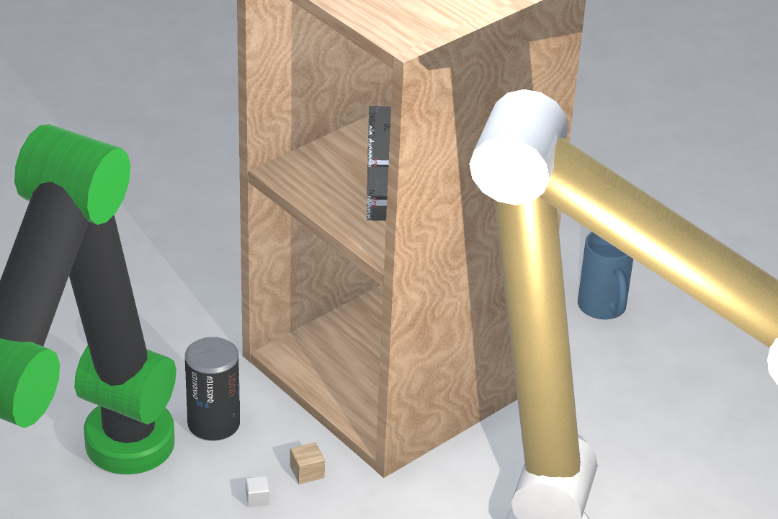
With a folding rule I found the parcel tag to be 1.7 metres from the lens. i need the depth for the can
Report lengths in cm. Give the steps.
Physical size ≈ 13.3 cm
Opposite edges: (211, 336), (213, 440)
Size in the image = √((213 − 211)² + (440 − 336)²) = 104 px
Focal length ≈ 1930 px
Depth = focal length × physical size / size in the image = 1930 × 13.3 / 104 = 246.8 cm
